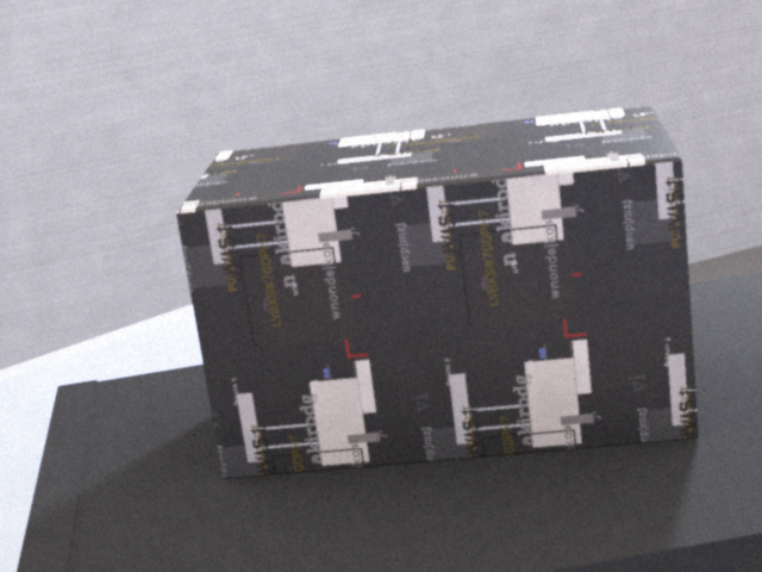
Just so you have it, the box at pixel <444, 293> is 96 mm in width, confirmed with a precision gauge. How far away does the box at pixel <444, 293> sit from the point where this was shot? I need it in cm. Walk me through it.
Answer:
Physical size: about 9.6 cm (your figure)
Endpoints: (194, 313), (689, 270)
Size in the image = sqrt((689 - 194)^2 + (313 - 270)^2) = 497 px
Focal length: about 1430 px
Depth = focal length * physical size / size in the image = 1430 * 9.6 / 497 = 27.6 cm
